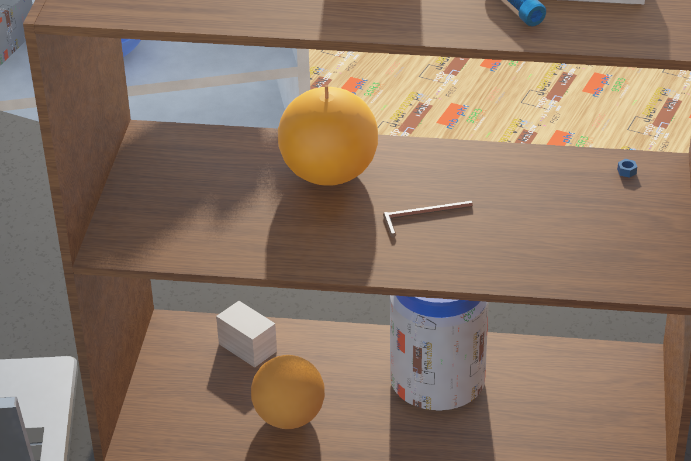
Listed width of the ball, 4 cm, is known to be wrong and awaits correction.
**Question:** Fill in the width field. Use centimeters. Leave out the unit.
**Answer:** 6

